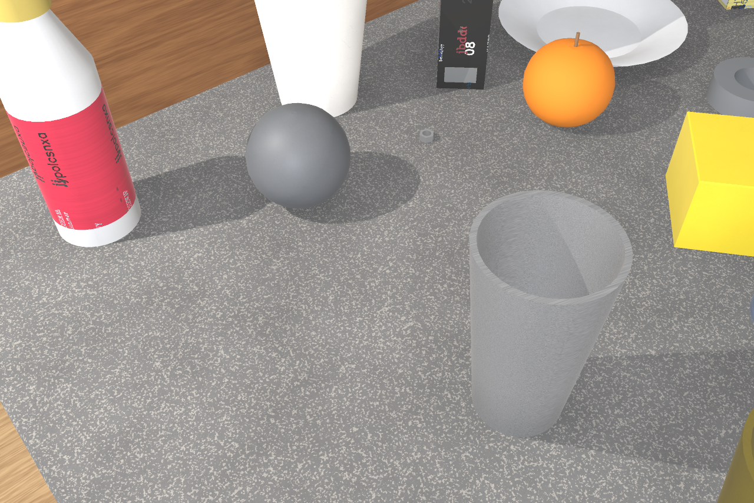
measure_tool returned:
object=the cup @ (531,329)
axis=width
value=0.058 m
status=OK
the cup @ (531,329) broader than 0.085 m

No.

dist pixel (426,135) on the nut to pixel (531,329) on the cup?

0.272 m.

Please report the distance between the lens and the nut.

0.551 m.

